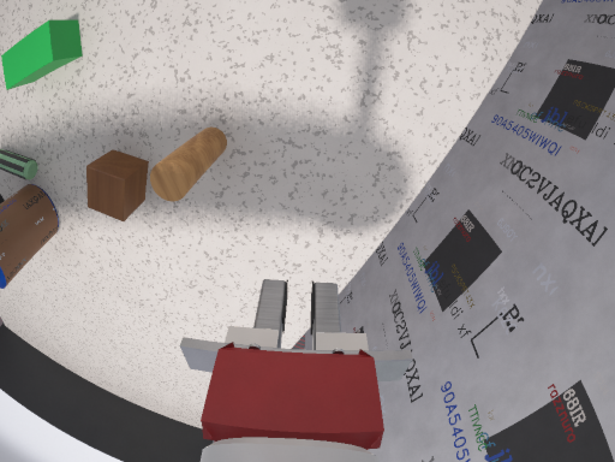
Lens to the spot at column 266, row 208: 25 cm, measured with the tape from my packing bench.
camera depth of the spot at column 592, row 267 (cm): 24.4
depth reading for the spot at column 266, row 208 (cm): 25
